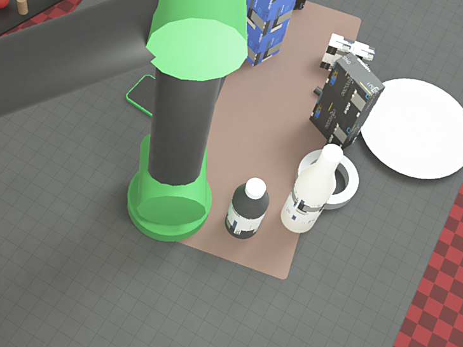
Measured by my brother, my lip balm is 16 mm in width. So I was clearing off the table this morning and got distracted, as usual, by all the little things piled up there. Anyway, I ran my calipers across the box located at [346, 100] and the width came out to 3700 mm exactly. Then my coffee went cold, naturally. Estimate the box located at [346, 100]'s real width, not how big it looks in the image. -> Roughly 95 mm. The 3700 mm figure must have the wrong number or unit.
